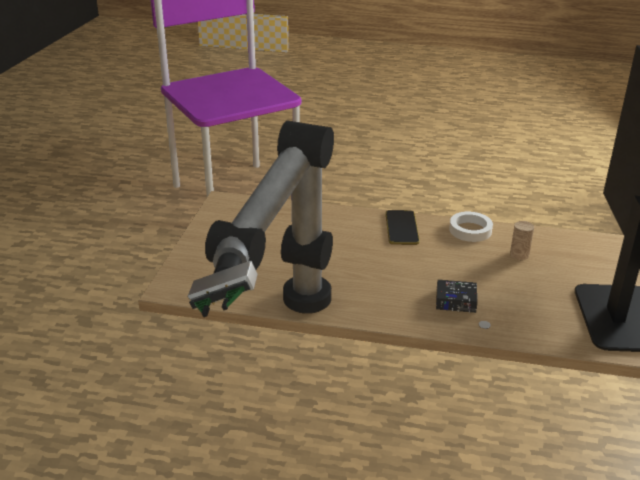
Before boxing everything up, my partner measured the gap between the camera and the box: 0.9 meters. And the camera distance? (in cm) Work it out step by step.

Distance = 90.0 cm (from the question)
So the depth is 90.0 cm.
